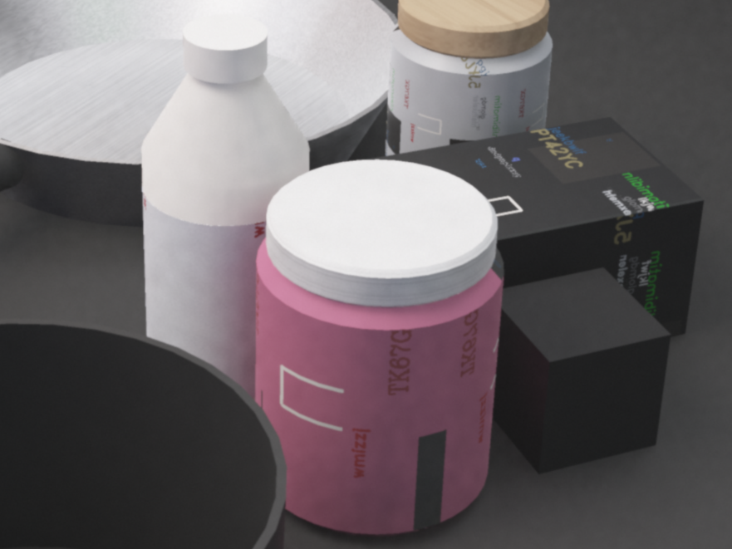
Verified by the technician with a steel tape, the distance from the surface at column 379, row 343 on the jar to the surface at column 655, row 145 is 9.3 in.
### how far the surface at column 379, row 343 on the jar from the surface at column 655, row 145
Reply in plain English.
In the real scene, the surface at column 379, row 343 on the jar and the surface at column 655, row 145 are separated by 9.3 in, point to point.

